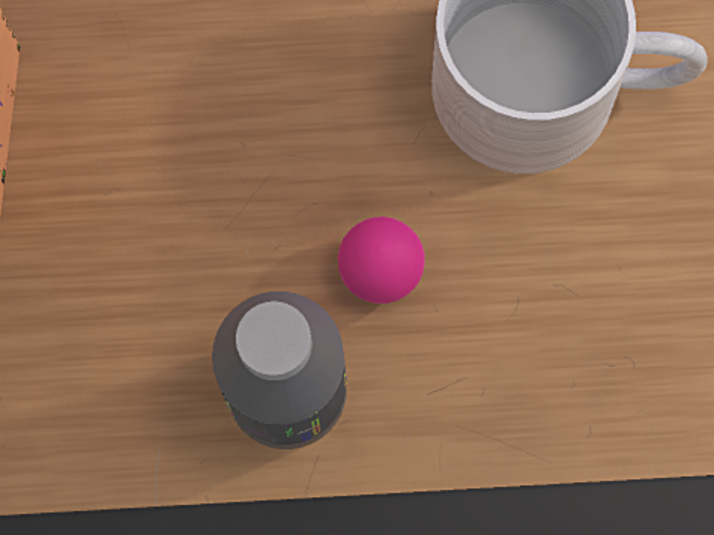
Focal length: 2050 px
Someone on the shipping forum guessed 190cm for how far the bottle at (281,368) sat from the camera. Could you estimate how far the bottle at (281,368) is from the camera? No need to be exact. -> 82cm
